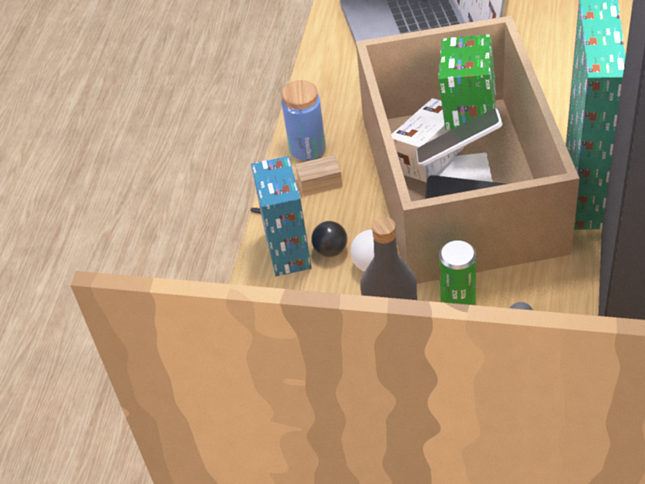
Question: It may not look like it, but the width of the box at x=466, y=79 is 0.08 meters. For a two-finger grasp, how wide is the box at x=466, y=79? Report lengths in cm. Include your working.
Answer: True span ≈ 8.0 cm, as given
No estimate is needed, so the answer is 8.0 cm.
